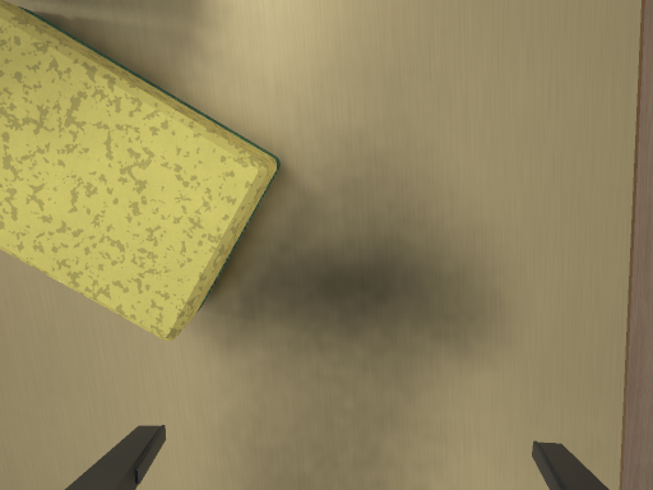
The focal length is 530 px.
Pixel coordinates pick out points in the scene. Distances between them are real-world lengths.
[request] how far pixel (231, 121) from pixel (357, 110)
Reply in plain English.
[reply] 3.7 centimetres or so.
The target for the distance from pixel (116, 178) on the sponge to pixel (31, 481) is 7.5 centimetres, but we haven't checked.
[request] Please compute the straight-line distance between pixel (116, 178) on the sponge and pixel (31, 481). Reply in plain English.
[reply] It comes to 12.3 centimetres.
